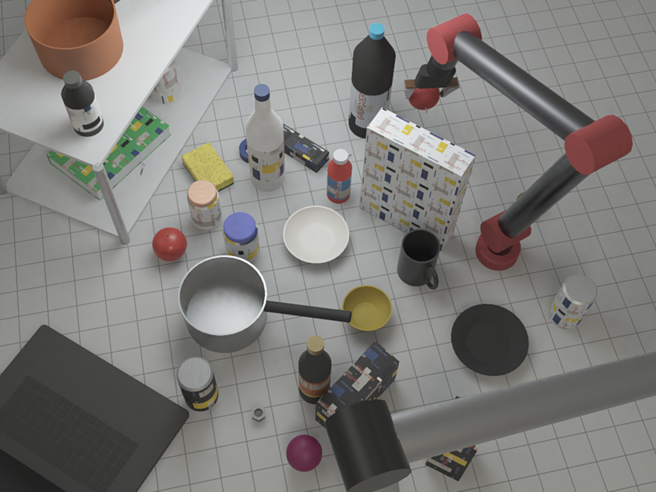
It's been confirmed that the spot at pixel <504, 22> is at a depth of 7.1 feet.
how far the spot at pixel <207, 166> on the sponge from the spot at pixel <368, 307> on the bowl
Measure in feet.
About 1.5 feet
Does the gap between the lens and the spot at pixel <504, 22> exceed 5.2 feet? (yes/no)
Yes
